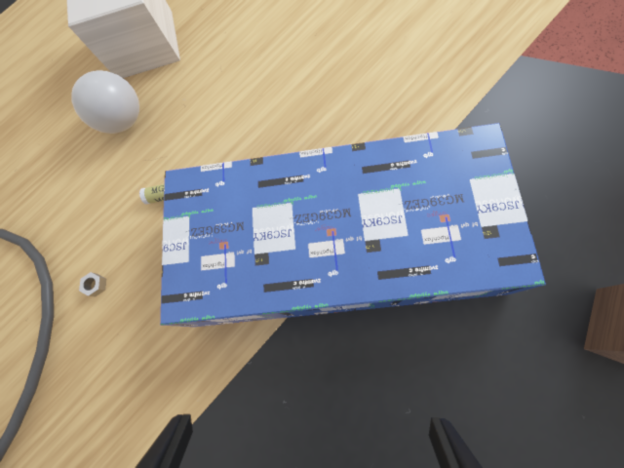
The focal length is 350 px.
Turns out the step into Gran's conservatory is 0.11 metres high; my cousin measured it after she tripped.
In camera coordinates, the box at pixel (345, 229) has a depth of 0.174 metres.
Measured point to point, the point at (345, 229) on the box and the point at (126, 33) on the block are 0.203 metres apart.
